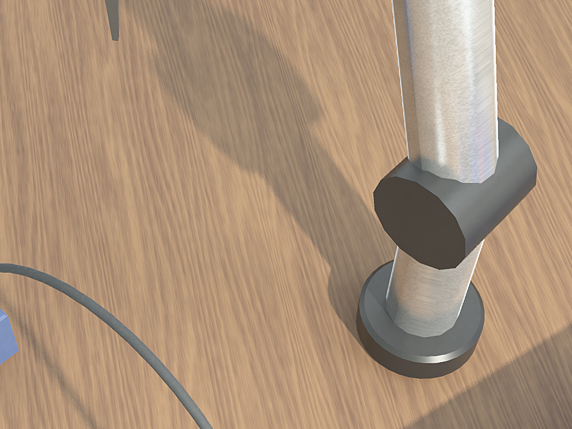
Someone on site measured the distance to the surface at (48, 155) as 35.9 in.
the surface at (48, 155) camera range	35.9 in
